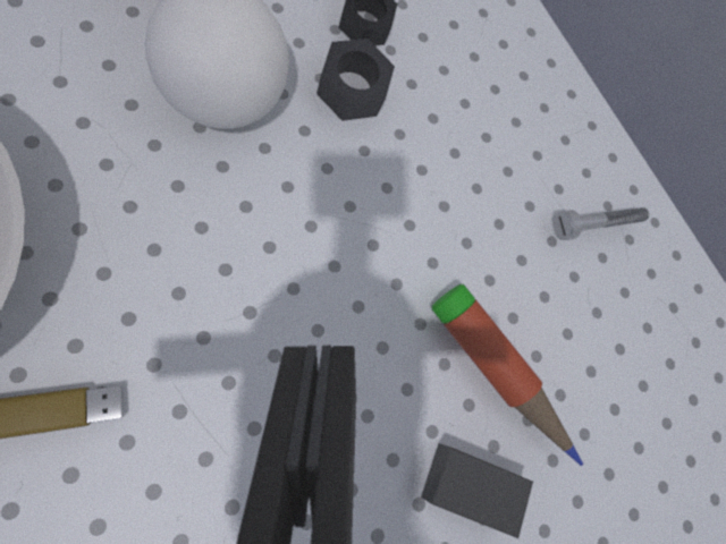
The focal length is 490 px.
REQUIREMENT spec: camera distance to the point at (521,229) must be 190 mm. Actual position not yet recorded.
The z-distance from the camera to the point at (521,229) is 250 mm.
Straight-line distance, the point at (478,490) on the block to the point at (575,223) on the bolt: 134 mm.
